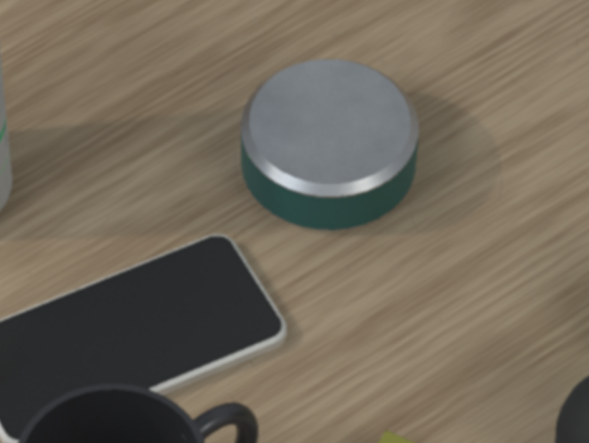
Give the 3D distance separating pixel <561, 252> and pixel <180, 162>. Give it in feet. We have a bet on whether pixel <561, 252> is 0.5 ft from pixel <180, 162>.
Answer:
0.6
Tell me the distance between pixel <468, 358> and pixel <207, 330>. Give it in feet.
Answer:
0.4
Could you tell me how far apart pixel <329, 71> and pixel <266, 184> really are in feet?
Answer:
0.2
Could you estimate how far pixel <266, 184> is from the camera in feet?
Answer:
5.1
